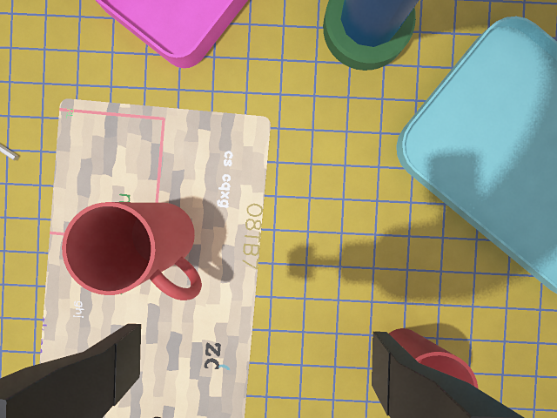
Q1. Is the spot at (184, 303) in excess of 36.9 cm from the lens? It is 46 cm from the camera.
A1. yes

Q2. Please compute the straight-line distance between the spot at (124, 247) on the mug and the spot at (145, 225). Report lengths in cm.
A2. 13.9 cm

